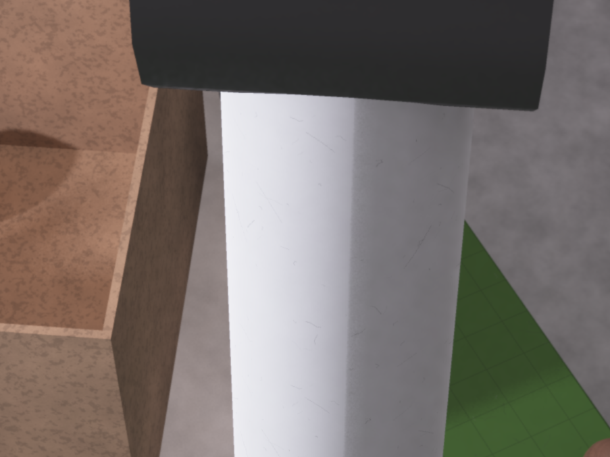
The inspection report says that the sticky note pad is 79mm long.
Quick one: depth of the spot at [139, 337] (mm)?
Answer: Estimated at 1004mm.
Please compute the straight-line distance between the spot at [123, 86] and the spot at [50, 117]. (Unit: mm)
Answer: 65mm
